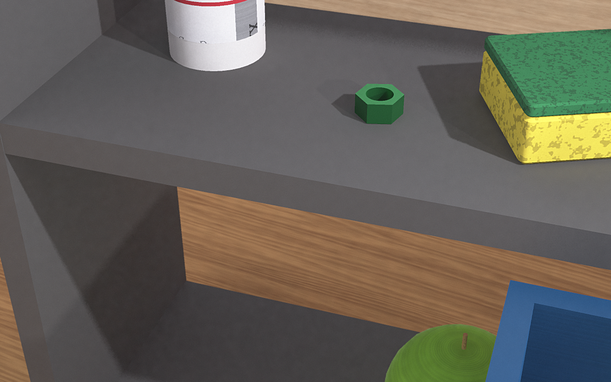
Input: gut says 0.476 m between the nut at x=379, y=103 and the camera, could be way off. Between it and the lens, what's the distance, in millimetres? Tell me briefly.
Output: About 417 mm from the camera.
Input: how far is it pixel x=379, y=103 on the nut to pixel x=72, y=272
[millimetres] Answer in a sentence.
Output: My estimate is 207 mm.
